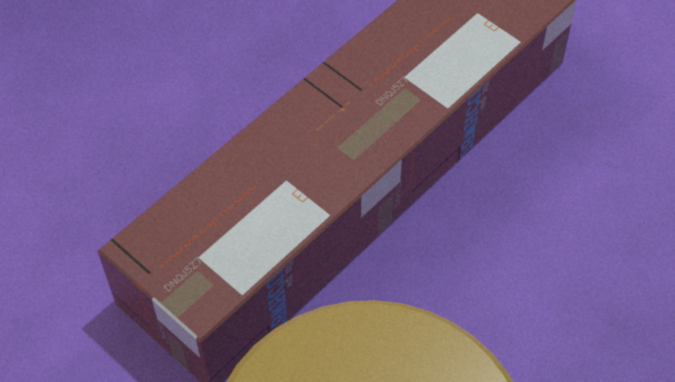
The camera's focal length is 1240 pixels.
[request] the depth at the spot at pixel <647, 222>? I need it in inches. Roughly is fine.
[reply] 18 in
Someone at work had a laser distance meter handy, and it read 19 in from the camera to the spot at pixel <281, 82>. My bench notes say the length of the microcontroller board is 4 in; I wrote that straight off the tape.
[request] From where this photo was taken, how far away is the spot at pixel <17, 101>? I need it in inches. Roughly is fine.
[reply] 19 in
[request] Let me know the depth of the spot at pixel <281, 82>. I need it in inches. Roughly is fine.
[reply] 19 in
